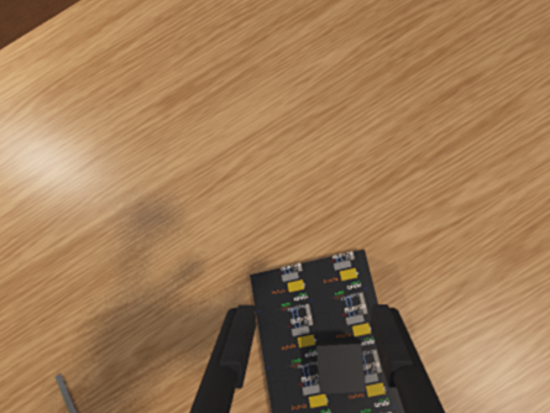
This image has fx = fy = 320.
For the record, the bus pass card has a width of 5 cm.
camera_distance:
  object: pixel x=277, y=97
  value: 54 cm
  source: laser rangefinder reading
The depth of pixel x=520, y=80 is 46 cm.
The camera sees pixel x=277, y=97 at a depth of 54 cm.
